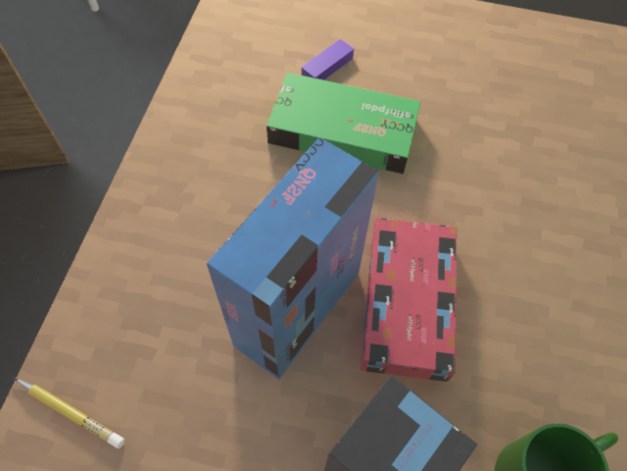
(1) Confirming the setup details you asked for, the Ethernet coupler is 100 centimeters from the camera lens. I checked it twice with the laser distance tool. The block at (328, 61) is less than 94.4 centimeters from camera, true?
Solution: yes
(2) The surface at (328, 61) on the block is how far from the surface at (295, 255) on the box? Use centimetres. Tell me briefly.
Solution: 43.9 centimeters or so.
